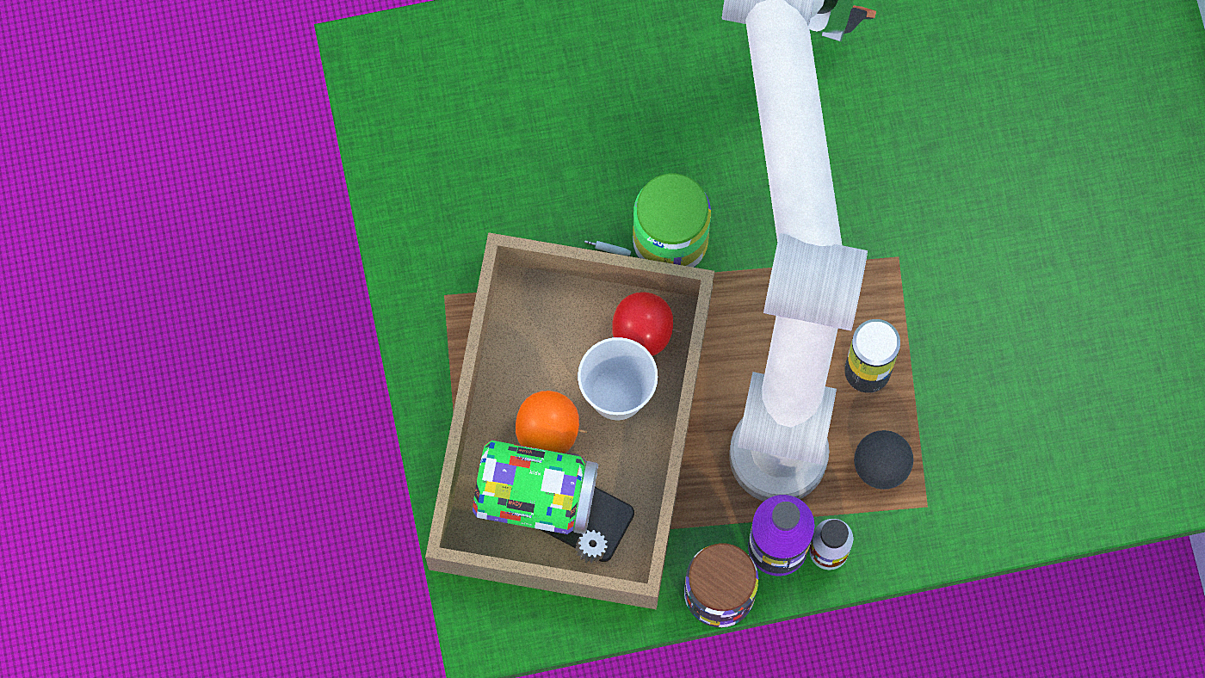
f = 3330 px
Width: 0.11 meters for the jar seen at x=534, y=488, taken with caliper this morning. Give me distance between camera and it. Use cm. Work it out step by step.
True size ≈ 11.0 cm, as given
Opposite edges: (527, 527), (542, 449)
Size in pixels = sqrt((542 - 527)^2 + (527 - 449)^2) = 79 px
Distance = focal length * true size / size in pixels = 3330 * 11.0 / 79 = 463.7 cm
